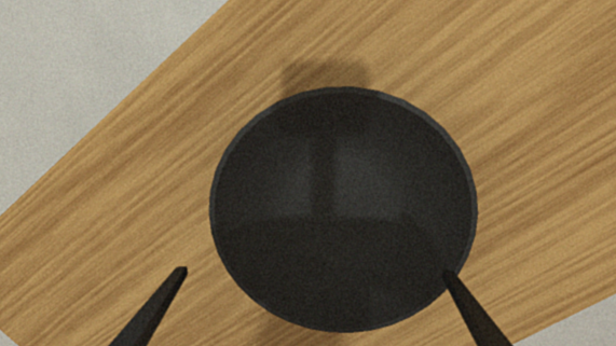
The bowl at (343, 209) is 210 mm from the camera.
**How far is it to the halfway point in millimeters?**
105 mm

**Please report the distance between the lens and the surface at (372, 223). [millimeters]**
Approximately 211 mm

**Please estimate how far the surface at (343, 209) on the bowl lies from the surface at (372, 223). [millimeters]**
Approximately 22 mm

